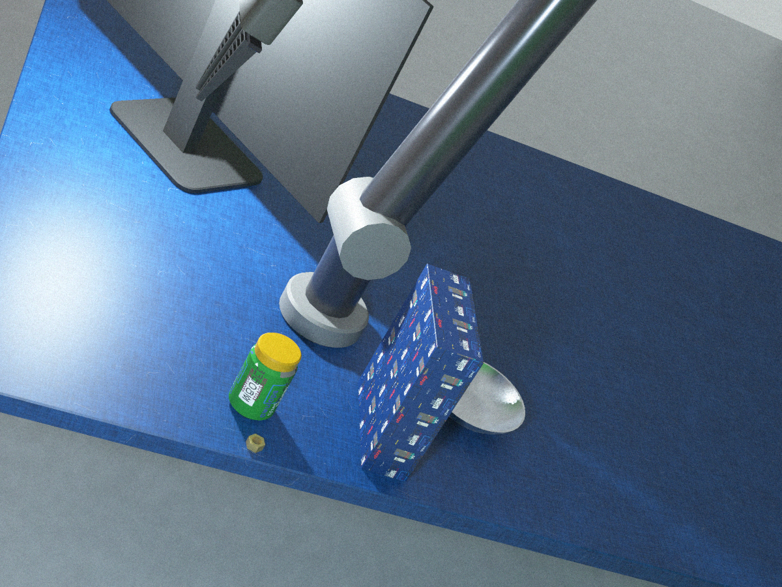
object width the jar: 6 cm.
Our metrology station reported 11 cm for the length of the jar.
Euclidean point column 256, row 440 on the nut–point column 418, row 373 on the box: 22 cm.
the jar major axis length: 11 cm.
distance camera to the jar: 148 cm.
